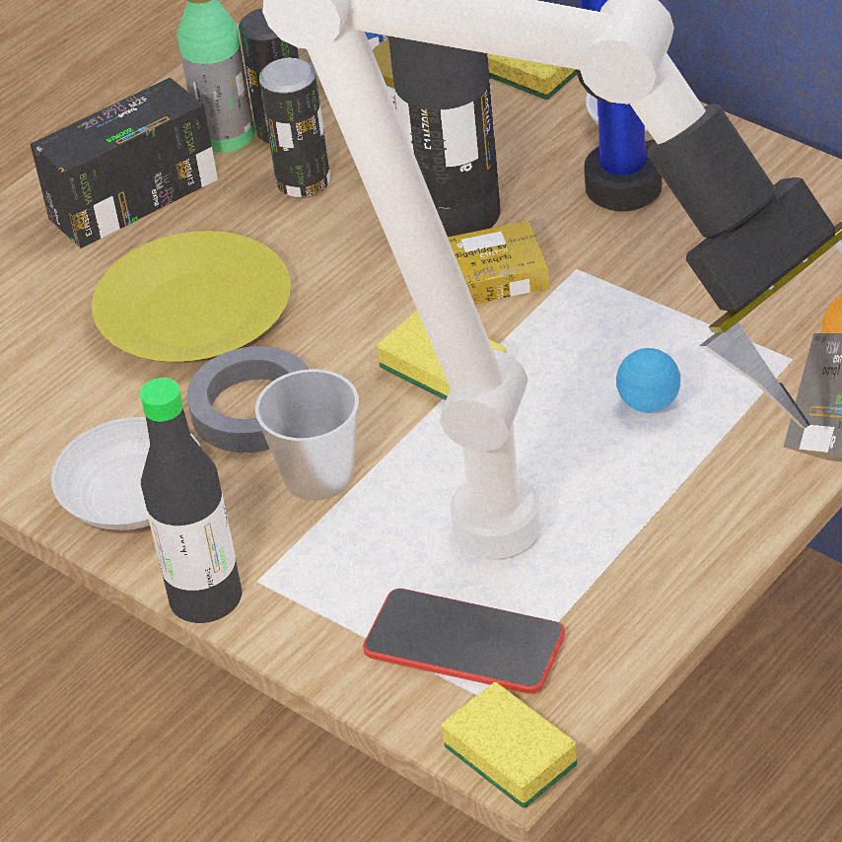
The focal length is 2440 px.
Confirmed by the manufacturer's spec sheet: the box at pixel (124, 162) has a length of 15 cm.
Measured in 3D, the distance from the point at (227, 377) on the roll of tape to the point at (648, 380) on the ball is 34 cm.
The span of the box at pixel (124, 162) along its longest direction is 15 cm.
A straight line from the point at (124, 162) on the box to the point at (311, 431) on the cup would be 34 cm long.
